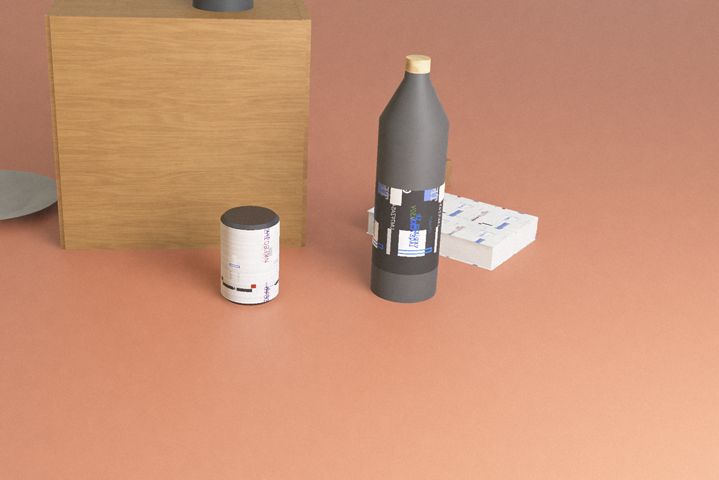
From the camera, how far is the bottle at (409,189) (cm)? 133 cm
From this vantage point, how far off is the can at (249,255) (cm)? 134 cm
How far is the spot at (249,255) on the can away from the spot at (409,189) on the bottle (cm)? 21 cm
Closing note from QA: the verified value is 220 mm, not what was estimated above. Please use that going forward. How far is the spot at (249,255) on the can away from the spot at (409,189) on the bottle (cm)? 22 cm
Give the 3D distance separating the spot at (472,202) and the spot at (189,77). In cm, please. 49 cm
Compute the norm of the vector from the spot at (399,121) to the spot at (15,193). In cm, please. 71 cm
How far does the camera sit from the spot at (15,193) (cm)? 172 cm
